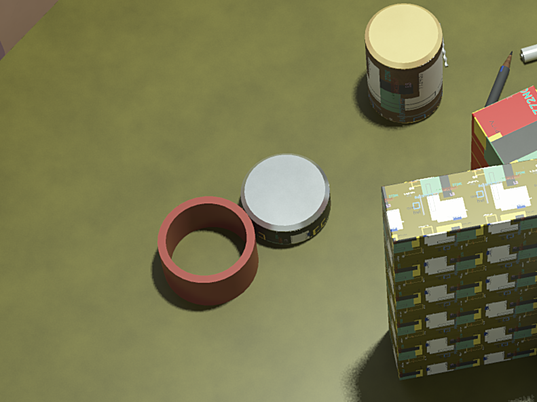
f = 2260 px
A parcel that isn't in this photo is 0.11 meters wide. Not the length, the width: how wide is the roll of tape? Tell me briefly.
Roughly 0.09 meters.
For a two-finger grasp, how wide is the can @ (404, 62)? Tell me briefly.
Probably around 0.07 meters.
